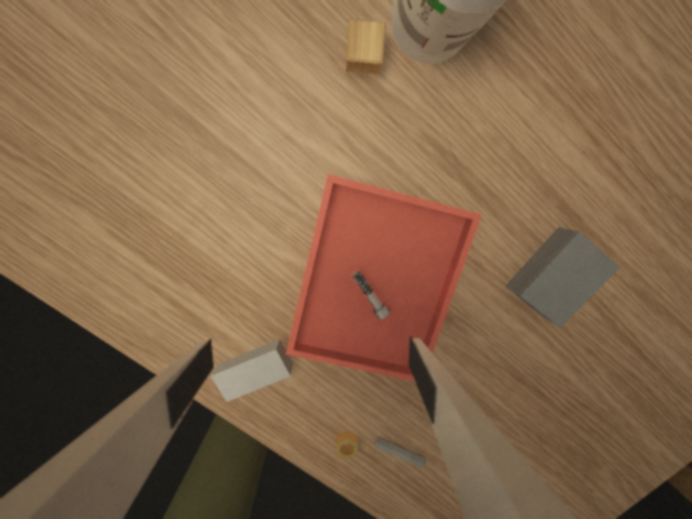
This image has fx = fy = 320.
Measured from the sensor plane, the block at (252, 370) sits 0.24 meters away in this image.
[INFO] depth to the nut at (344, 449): 0.276 meters
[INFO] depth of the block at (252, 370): 0.24 meters
